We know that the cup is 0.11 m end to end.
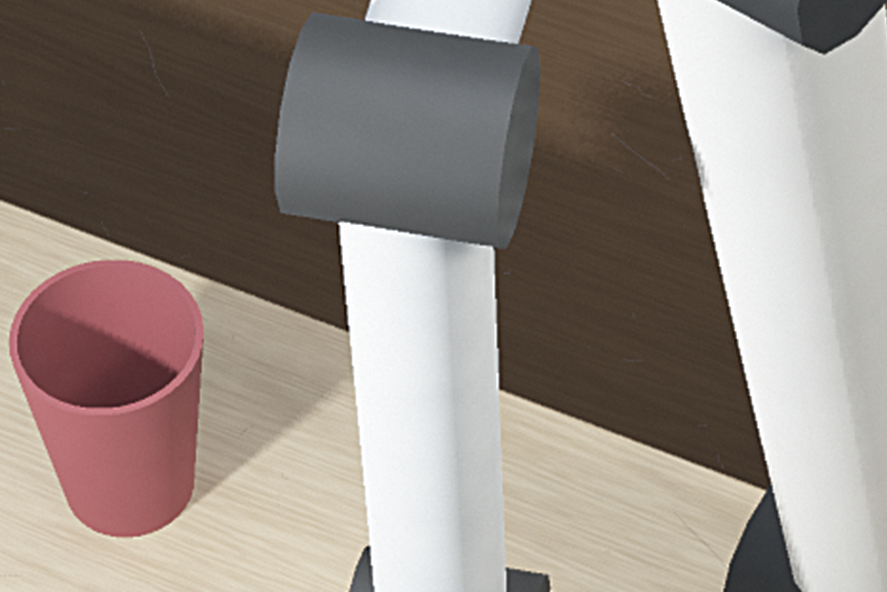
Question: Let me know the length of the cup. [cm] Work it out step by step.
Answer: Physical size = 11.0 cm (from the question)
Answer: 11.0 cm
